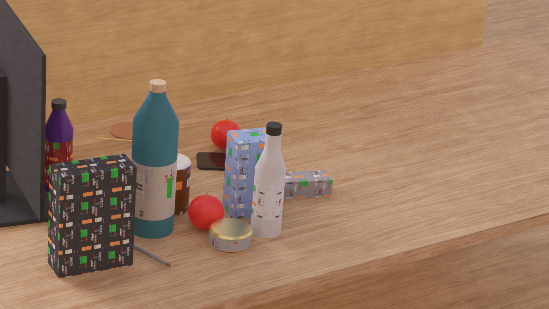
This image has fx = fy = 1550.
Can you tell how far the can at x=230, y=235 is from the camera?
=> 2.97 m
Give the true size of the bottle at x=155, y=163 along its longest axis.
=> 0.32 m
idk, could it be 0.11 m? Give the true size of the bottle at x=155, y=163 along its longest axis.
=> 0.32 m
